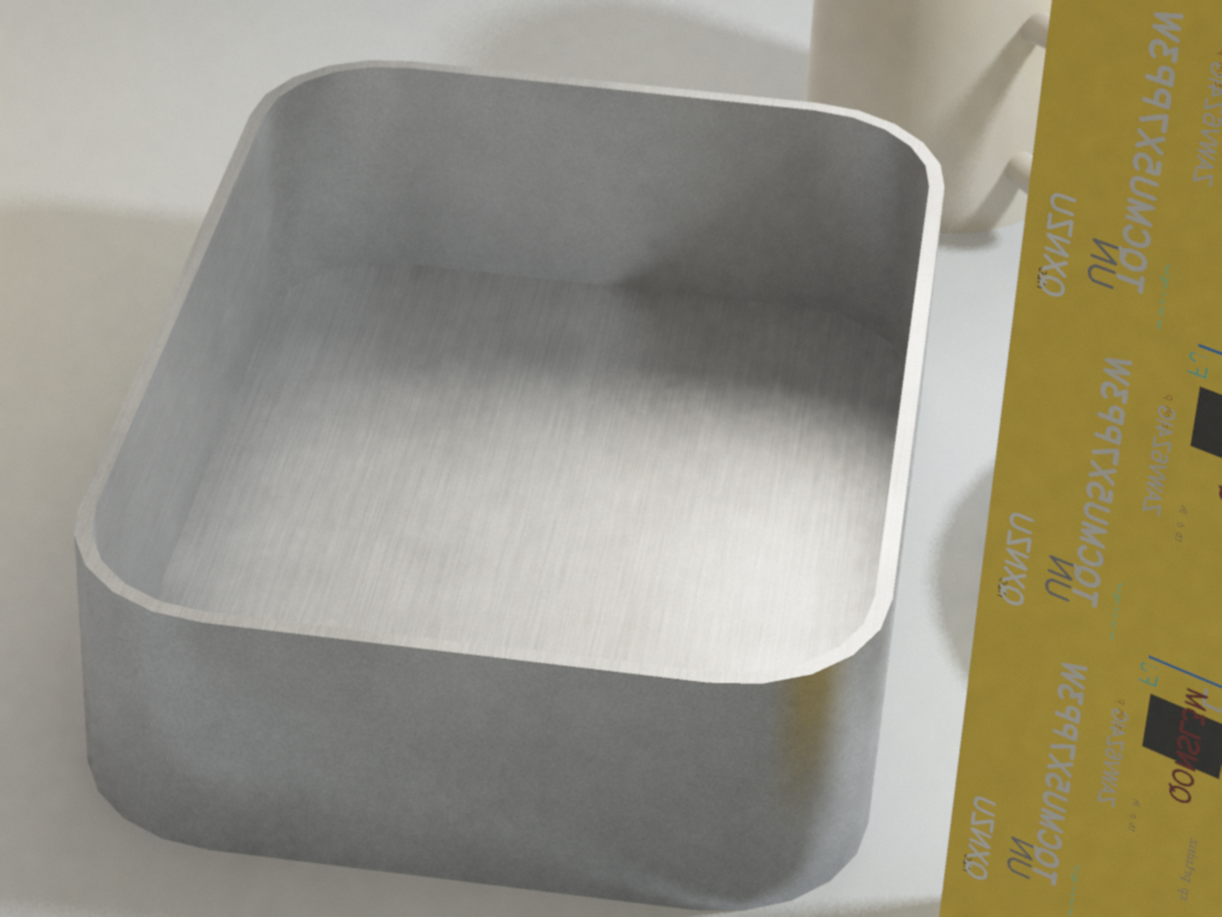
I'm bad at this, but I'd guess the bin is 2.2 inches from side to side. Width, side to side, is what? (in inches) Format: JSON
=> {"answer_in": 7.7}
